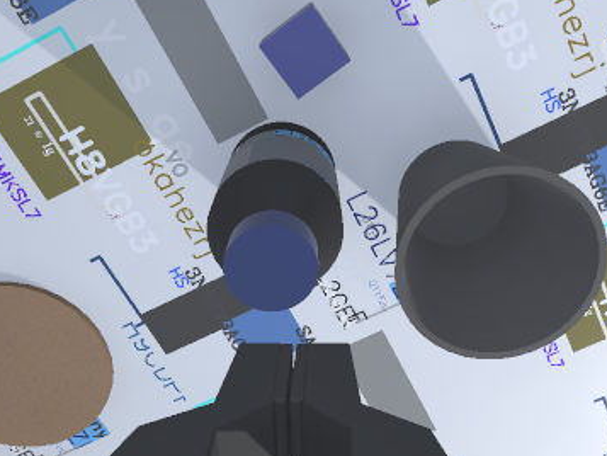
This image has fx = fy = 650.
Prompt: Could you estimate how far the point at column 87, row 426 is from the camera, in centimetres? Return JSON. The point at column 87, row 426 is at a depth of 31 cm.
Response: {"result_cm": 31}

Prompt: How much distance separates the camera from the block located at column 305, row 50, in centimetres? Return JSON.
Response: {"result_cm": 22.6}

